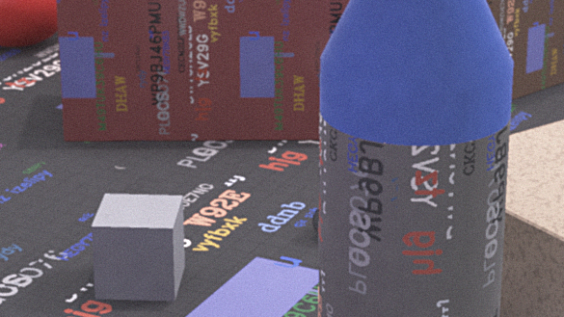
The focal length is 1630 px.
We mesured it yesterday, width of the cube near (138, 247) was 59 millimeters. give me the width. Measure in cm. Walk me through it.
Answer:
Real span ≈ 5.9 cm (as stated)
Answer: 5.9 cm
